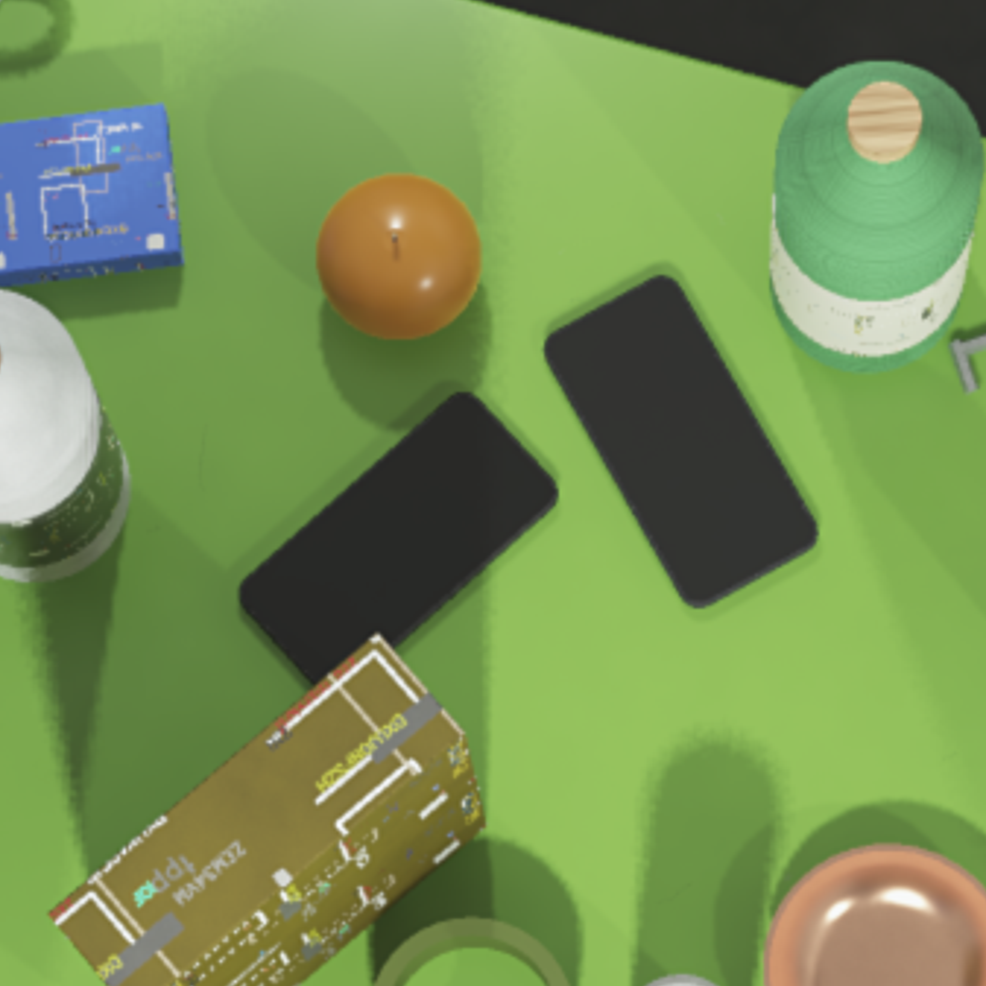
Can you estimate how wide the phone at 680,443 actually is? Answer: 0.2 ft wide.
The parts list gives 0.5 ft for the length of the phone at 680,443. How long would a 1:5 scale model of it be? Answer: That would be 0.1 ft.
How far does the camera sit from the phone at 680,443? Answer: The depth is 10.4 ft.
